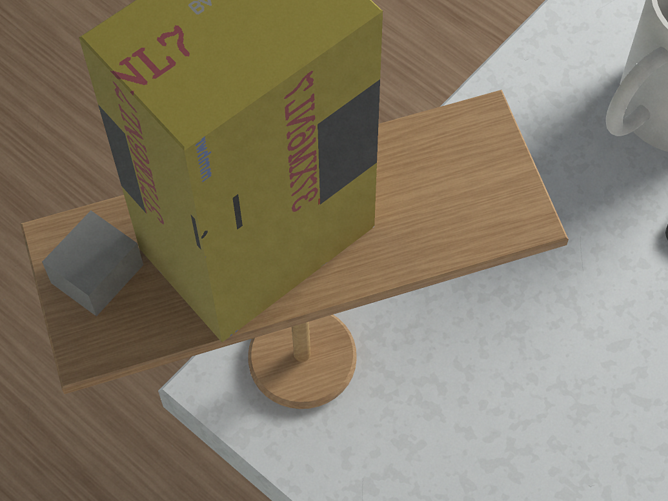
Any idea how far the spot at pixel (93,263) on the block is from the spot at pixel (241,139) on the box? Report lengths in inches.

6

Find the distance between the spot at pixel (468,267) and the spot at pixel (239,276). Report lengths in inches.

4.7

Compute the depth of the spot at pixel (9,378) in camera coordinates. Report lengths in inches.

68

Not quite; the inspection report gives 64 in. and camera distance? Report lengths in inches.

64

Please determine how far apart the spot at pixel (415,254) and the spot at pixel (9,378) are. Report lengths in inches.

42.6

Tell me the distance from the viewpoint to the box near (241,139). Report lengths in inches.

19.4

